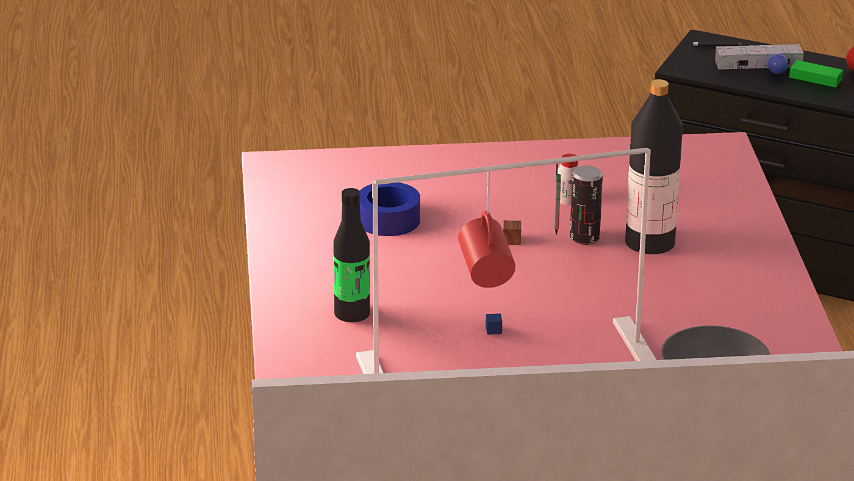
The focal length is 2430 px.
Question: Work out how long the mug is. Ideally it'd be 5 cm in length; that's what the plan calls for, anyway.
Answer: roughly 11 cm

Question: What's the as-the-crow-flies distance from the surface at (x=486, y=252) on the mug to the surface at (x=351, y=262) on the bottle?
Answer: roughly 31 cm

